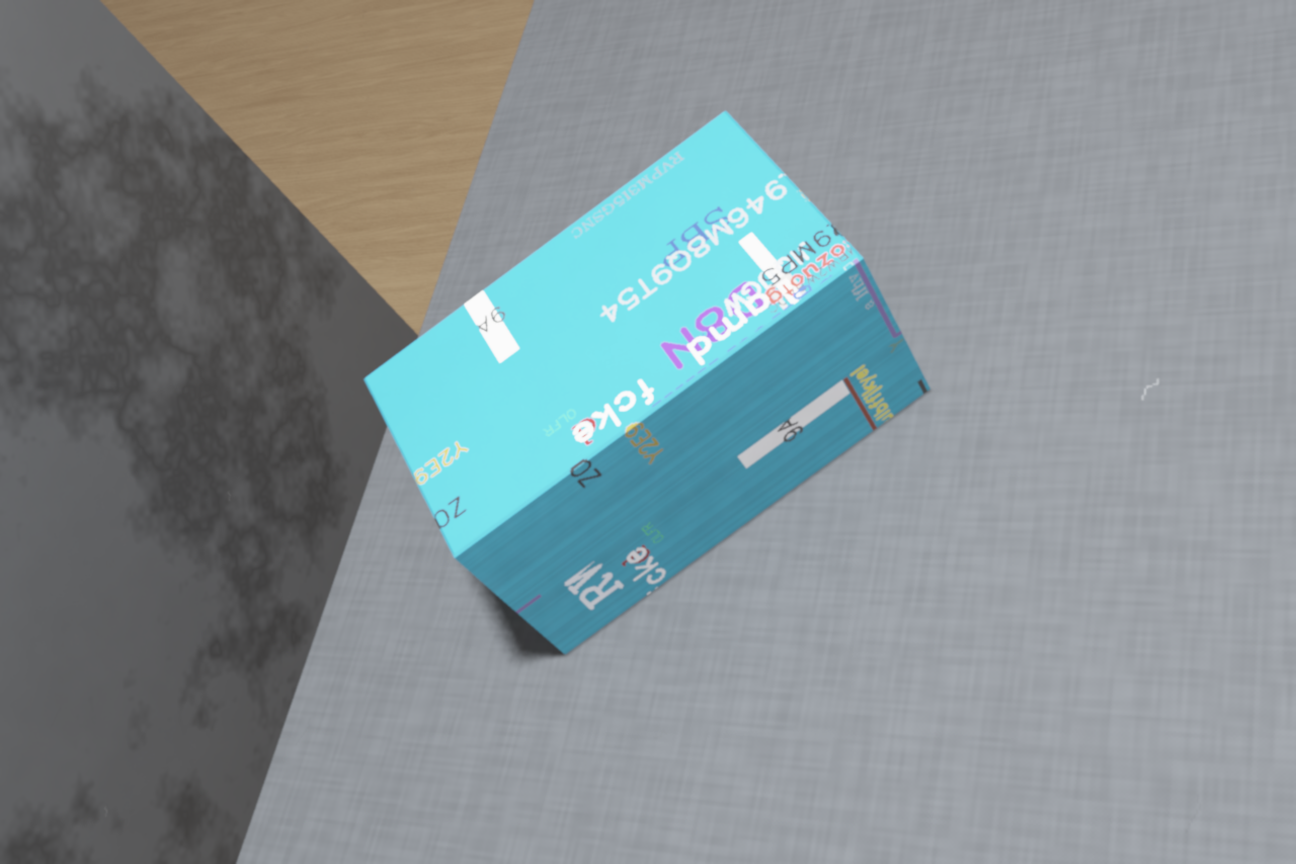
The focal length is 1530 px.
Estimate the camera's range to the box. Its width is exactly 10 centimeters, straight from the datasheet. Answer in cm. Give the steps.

Real span = 10.0 cm (from the question)
Endpoints: (443, 534), (843, 238)
Apparent span = sqrt((843 - 443)**2 + (534 - 238)**2) = 498 px
Depth = focal length * real span / apparent span = 1530 * 10.0 / 498 = 30.7 cm
